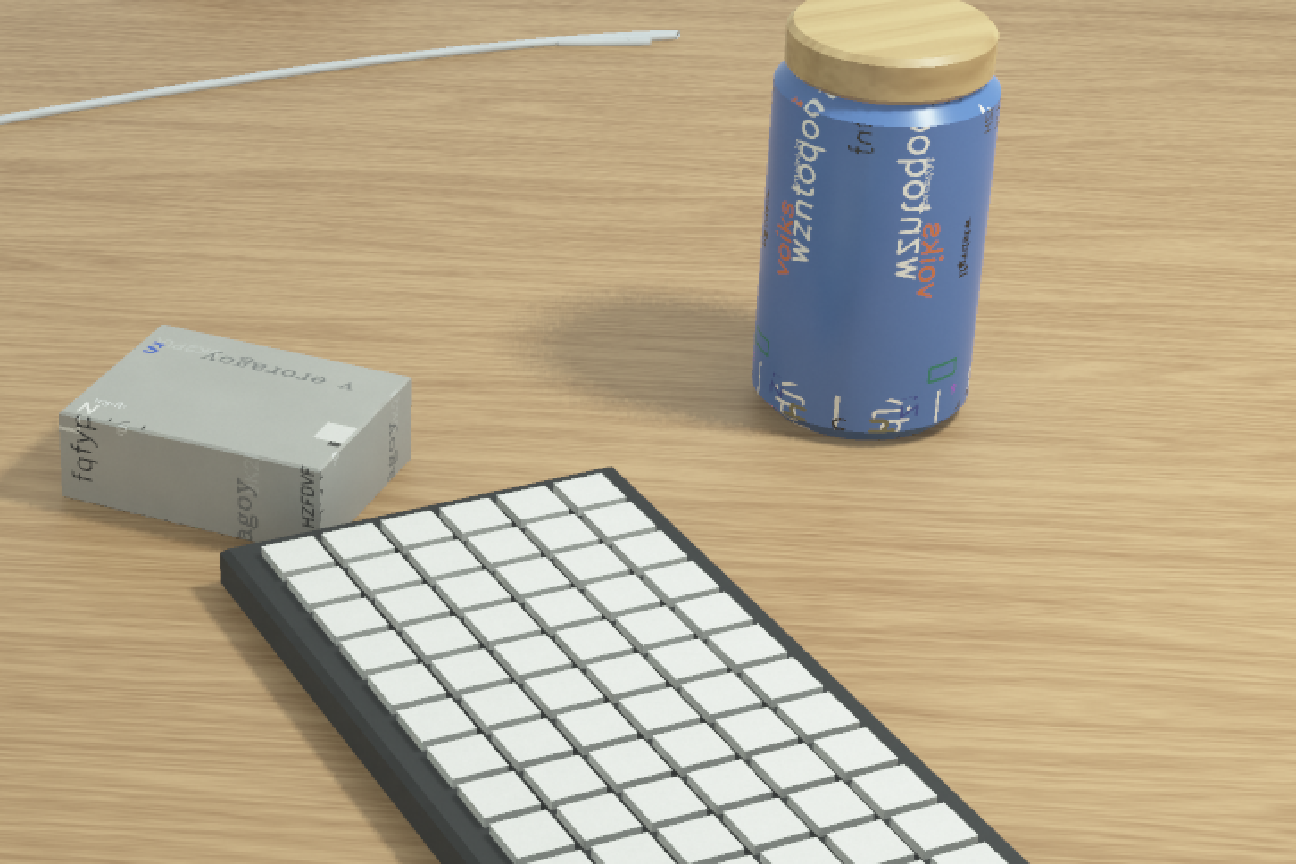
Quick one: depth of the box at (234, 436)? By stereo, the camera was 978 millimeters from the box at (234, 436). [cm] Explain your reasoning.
Depth ≈ 97.8 cm (your figure)
There's nothing to calculate: the depth is 97.8 cm.
